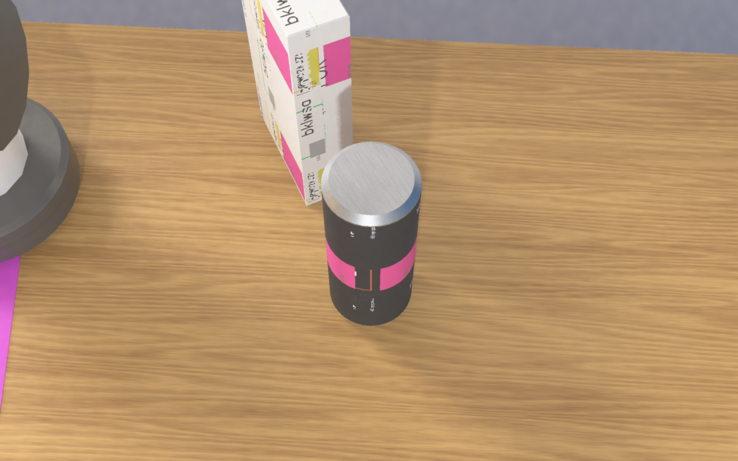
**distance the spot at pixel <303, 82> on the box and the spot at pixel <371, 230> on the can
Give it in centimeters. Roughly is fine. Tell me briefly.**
About 10 cm apart.

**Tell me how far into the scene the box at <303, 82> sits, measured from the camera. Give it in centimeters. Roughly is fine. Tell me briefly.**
I'd estimate 50 cm.

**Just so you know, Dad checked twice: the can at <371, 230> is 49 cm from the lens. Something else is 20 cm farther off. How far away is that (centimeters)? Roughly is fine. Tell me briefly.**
It works out to 69 cm.

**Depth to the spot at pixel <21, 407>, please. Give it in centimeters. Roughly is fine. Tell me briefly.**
That's 58 cm.

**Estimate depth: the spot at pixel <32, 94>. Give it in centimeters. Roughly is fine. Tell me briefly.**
The depth is 71 cm.

